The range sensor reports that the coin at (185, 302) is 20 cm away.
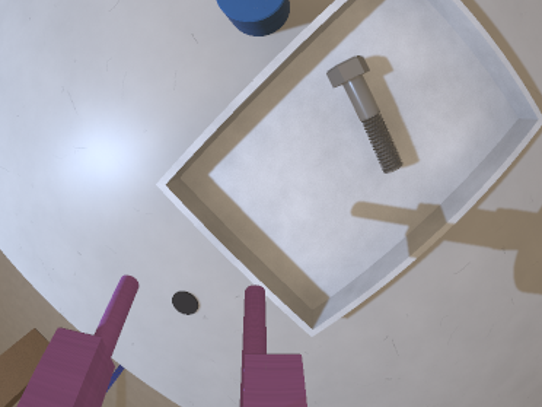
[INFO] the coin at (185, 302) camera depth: 20 cm.
